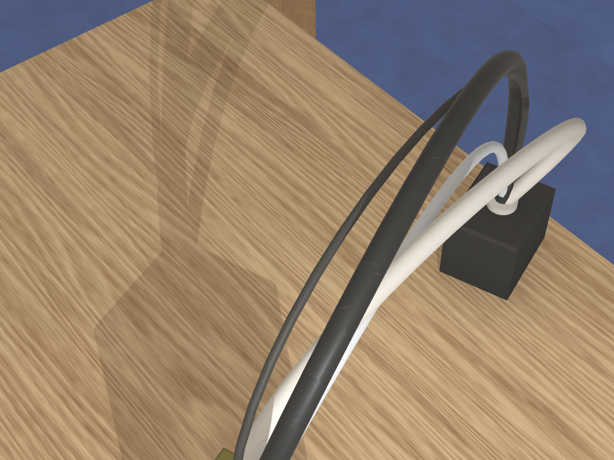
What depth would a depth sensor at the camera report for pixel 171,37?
997 millimeters
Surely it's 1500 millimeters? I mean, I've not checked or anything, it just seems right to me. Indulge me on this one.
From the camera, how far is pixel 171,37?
997 millimeters
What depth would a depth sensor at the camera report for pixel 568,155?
1824 millimeters
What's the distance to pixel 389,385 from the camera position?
741 millimeters
